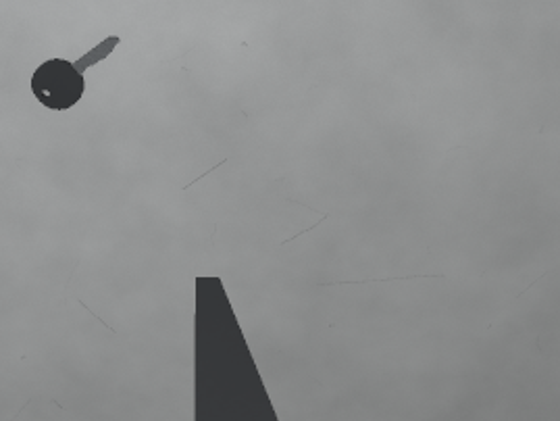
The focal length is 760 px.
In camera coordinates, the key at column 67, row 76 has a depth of 33.2 cm.
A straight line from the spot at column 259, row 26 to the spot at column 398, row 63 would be 6.6 cm long.
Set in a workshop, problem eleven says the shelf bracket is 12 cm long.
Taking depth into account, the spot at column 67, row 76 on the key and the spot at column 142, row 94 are 3.5 cm apart.
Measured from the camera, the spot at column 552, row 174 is 38.2 cm away.
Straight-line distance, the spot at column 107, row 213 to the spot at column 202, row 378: 27.6 cm.
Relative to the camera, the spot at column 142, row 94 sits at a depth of 34.4 cm.
